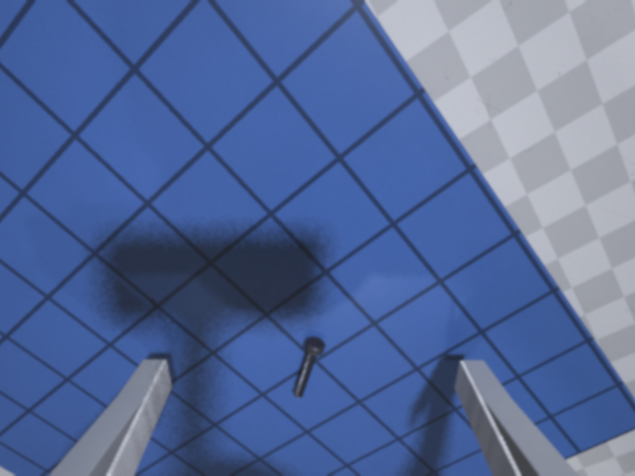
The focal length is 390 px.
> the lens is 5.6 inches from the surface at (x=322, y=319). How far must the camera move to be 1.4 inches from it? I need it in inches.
4.2
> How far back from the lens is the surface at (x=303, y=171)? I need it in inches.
4.7
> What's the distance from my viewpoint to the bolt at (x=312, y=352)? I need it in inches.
5.5
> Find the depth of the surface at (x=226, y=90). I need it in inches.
4.3
